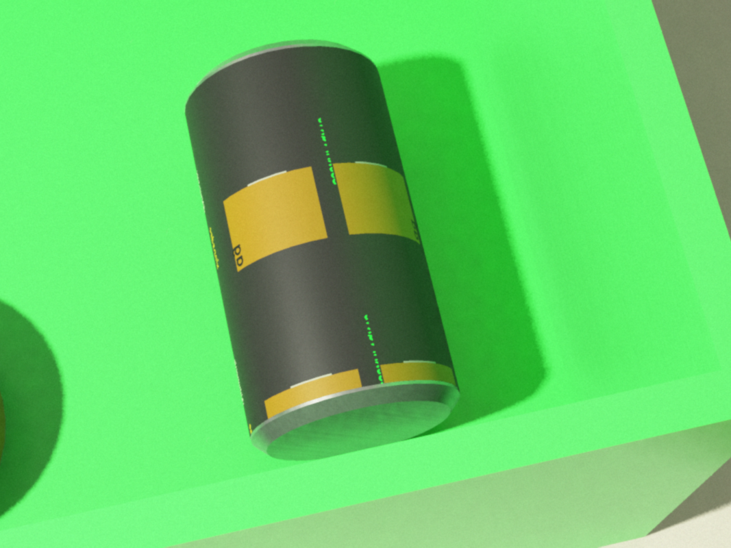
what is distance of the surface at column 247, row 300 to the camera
43.3 cm

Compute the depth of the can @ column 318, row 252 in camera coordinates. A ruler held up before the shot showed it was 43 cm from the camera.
43 cm

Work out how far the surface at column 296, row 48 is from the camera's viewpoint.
45.4 cm

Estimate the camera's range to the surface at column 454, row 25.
53.1 cm

